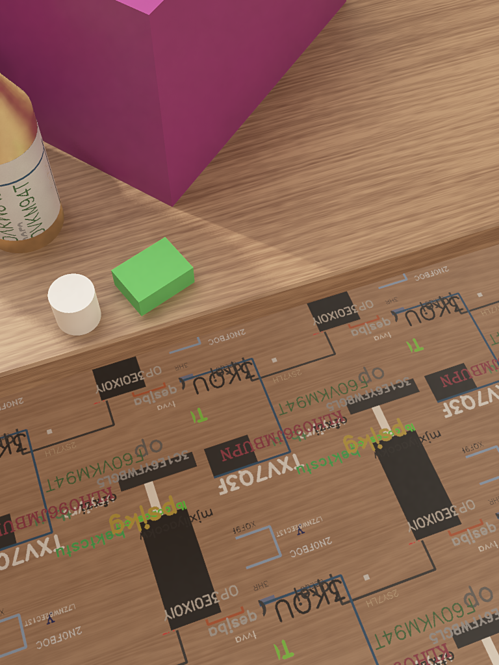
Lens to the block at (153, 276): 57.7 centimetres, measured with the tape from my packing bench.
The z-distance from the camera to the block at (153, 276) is 57.7 centimetres.
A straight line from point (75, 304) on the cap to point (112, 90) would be 13.9 centimetres long.
